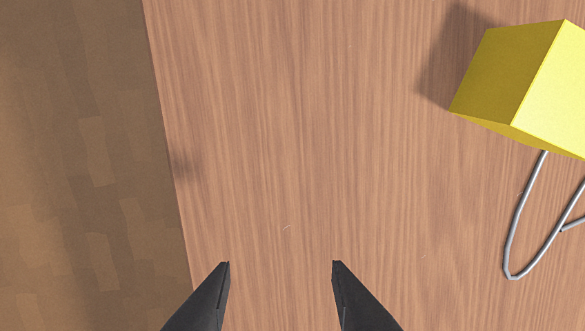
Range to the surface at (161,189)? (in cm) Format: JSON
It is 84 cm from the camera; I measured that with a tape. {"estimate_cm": 84}
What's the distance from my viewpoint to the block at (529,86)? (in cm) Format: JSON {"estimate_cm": 17.8}
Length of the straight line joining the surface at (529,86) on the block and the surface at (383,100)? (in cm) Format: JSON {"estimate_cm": 7.7}
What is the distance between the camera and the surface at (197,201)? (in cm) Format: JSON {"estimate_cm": 22.1}
